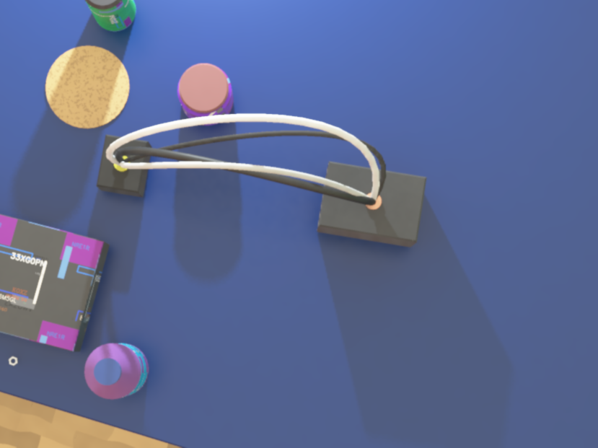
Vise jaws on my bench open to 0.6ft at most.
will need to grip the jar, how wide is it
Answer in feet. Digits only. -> 0.2
